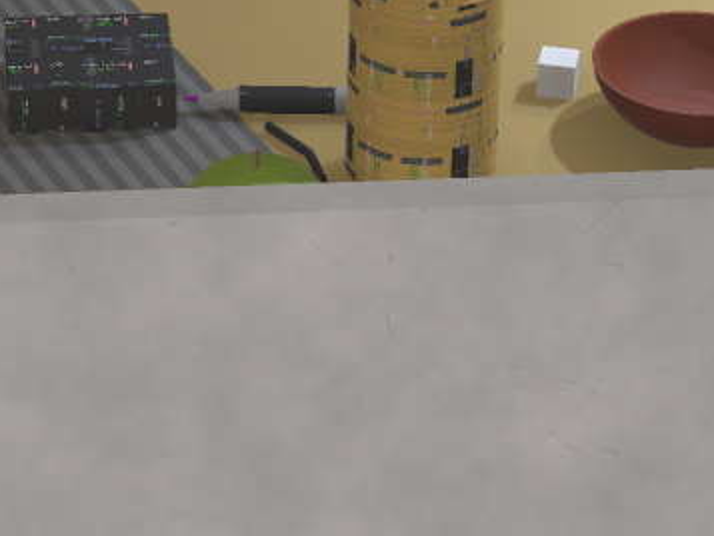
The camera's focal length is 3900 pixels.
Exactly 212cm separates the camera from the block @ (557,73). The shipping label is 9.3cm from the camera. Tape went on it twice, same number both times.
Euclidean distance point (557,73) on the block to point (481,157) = 12cm.
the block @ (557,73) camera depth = 212cm.
